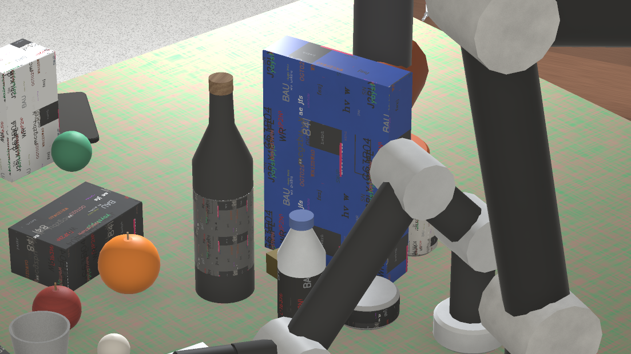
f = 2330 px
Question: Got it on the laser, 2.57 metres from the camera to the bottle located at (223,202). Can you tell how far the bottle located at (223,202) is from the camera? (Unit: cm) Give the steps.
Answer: Depth = 257.0 cm (as stated)
Answer: 257.0 cm
